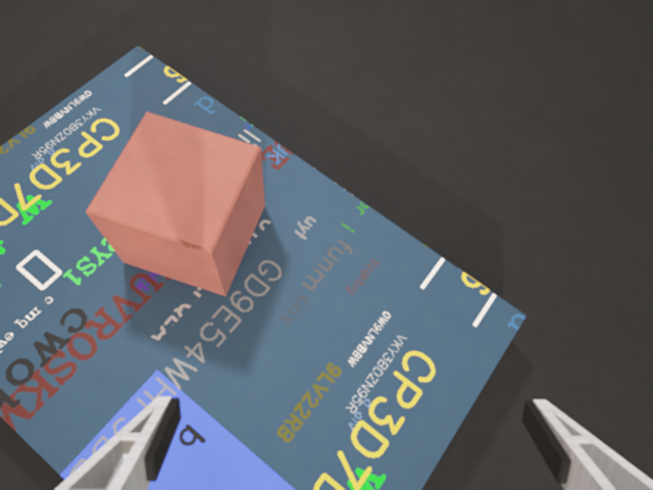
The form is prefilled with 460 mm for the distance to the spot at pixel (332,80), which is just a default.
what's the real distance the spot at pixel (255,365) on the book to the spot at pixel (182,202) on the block 75 mm
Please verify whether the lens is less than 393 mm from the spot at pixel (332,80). yes
